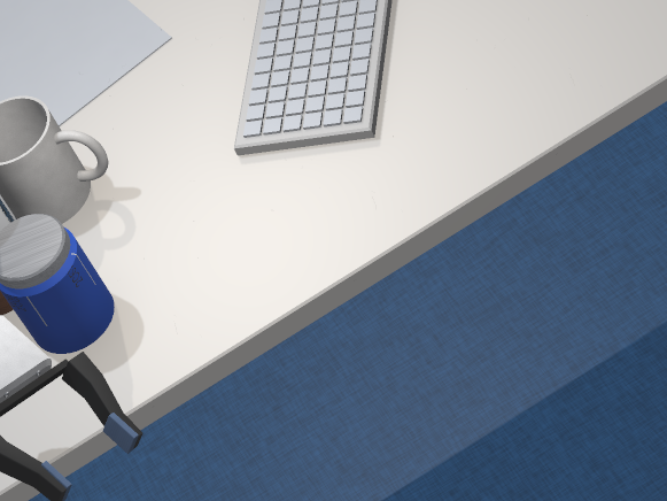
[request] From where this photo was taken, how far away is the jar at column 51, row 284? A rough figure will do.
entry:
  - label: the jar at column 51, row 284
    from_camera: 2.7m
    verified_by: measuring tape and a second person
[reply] 2.7m
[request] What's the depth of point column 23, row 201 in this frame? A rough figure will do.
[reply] approx. 2.9m
